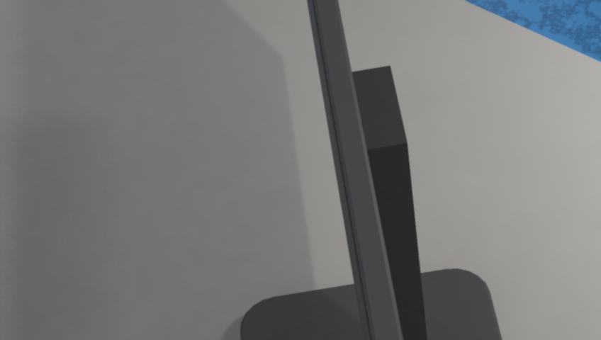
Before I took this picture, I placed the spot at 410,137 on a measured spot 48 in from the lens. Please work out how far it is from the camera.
48 in.

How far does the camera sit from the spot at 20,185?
About 49 in.

